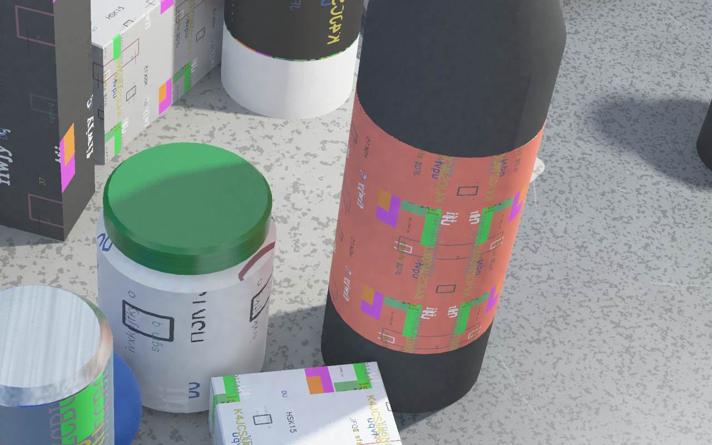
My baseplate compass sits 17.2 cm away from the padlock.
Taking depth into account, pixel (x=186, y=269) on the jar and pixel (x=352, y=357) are 10.1 cm apart.
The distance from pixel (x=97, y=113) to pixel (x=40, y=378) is 28.2 cm.
